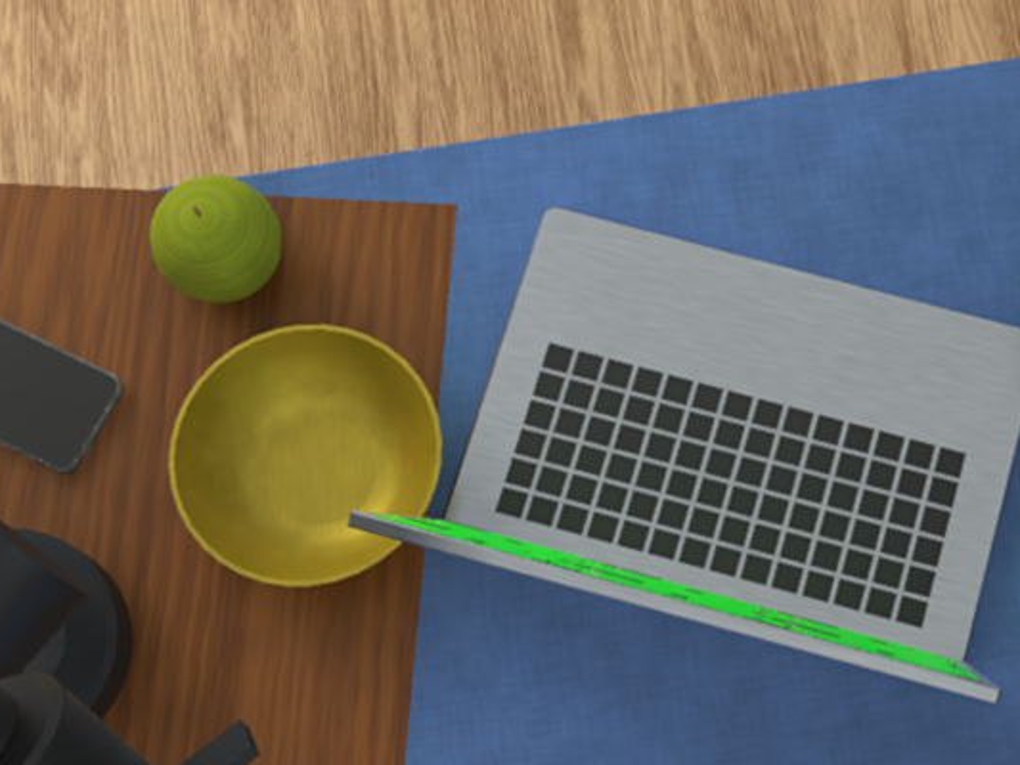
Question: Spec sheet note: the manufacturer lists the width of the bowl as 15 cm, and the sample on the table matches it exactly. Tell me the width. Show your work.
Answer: Physical size = 15.0 cm, as given
No estimate is needed, so the answer is 15.0 cm.
